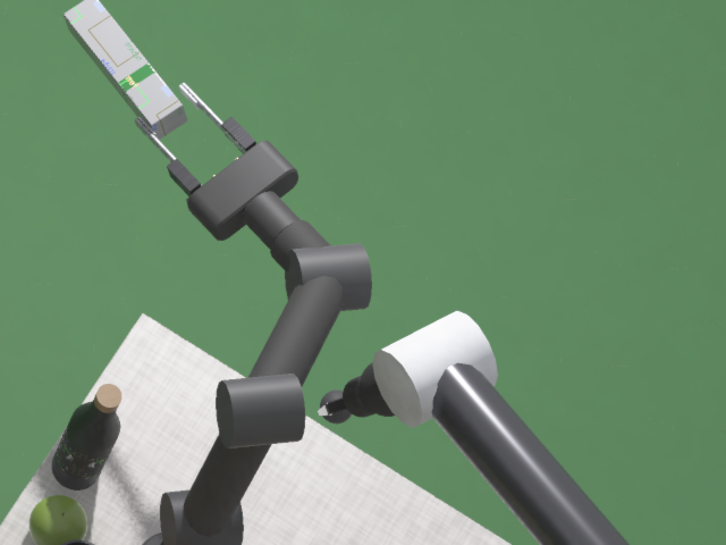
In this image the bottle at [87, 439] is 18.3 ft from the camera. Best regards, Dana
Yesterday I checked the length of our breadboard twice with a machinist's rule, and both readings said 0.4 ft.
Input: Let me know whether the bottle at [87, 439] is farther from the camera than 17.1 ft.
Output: Yes
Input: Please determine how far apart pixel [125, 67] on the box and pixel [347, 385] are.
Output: 1.7 ft
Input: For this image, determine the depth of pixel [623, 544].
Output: 16.6 ft
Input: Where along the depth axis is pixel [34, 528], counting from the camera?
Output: 18.5 ft
